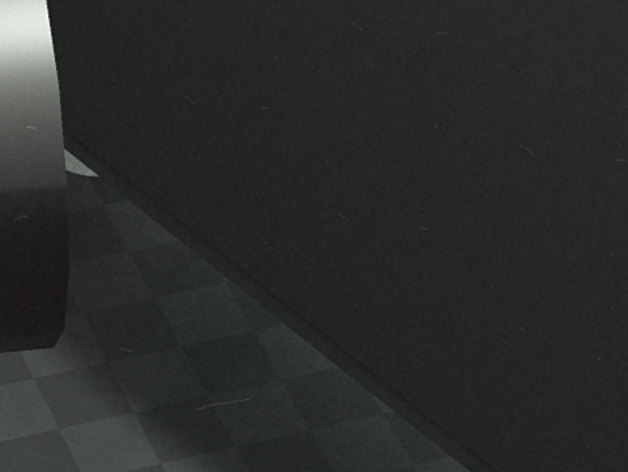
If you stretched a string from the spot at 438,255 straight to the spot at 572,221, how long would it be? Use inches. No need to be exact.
roughly 3 inches
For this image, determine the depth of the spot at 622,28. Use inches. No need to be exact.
roughly 57 inches
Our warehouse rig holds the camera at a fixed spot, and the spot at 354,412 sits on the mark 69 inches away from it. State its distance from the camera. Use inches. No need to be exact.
69 inches
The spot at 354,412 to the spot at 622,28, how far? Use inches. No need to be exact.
roughly 16 inches
